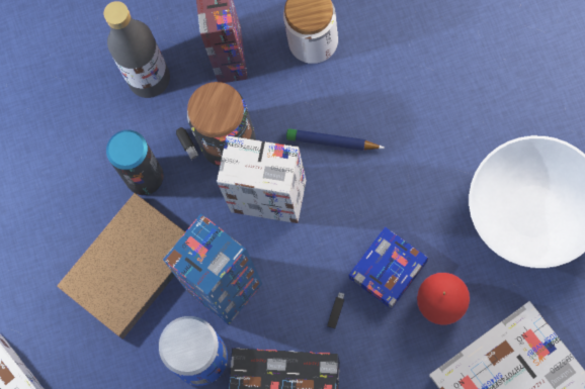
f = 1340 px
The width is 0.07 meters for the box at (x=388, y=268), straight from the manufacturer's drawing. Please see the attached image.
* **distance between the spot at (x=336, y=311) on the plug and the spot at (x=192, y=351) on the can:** 0.21 meters
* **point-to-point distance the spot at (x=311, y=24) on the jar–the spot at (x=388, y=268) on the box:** 0.33 meters
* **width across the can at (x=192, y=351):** 0.07 meters
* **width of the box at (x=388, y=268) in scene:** 0.07 meters
